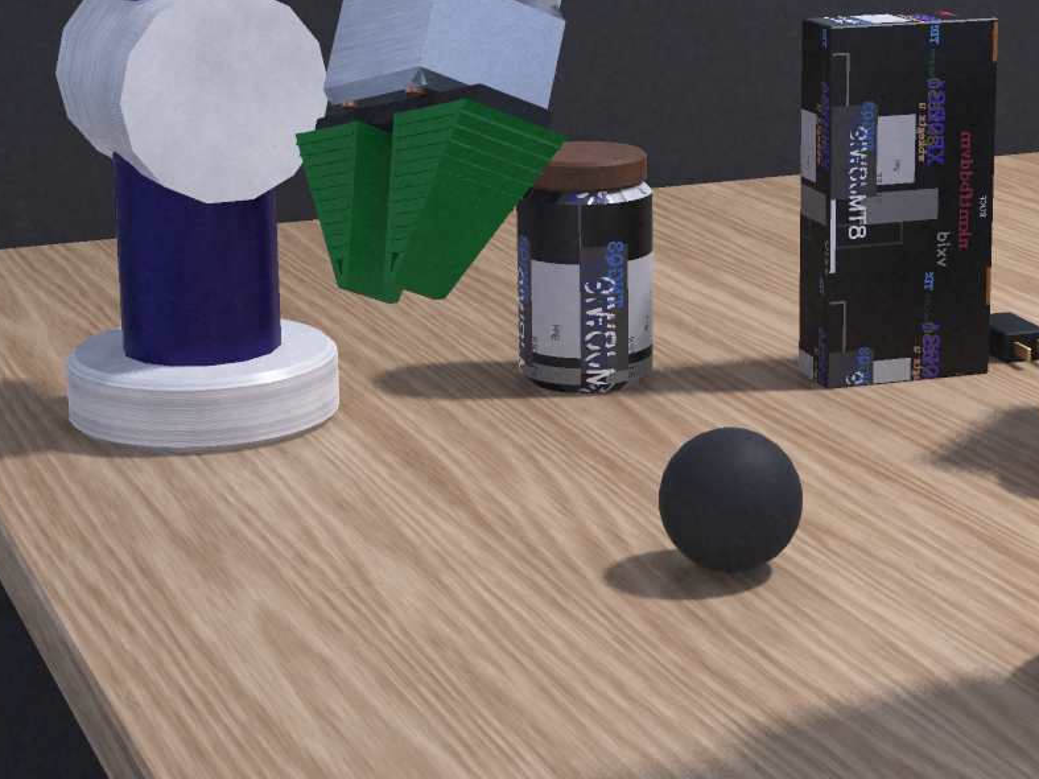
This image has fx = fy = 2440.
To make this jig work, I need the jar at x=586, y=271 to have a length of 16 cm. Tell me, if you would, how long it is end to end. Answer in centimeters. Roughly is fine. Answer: 13 cm.
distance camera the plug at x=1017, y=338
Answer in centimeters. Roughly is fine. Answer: 126 cm from the camera.
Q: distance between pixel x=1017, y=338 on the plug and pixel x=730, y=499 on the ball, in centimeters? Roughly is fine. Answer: It comes to 37 cm.
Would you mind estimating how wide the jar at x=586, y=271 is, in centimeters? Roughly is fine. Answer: Around 7 cm across.
